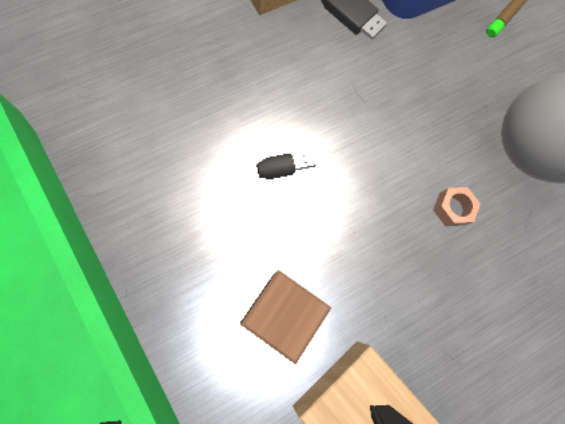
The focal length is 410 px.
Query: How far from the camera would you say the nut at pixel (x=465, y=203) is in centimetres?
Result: I'd say 22.8 centimetres.
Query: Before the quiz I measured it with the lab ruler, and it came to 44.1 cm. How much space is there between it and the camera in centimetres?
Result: The camera is 44.1 centimetres from the nut at pixel (x=465, y=203).
